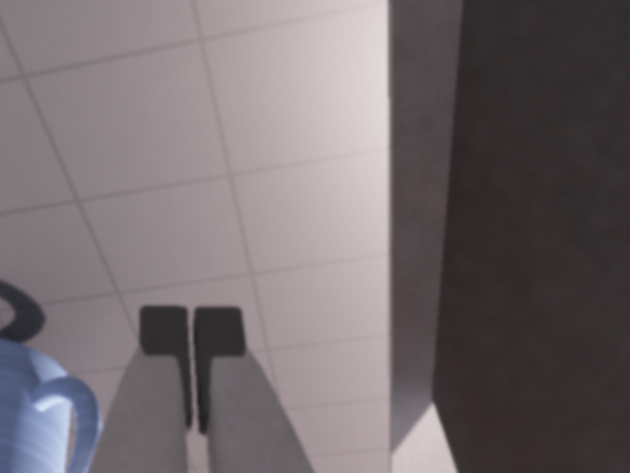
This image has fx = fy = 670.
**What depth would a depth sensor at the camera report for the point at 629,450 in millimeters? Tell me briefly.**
The point at 629,450 is at a depth of 971 mm.

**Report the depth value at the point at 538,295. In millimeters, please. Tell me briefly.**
Seen from the camera, the point at 538,295 lies at a depth of 1149 mm.

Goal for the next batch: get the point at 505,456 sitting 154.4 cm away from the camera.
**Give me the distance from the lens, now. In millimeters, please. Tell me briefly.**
Relative to the camera, the point at 505,456 sits at a depth of 1520 mm.

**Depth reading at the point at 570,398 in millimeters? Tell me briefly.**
Seen from the camera, the point at 570,398 lies at a depth of 1119 mm.

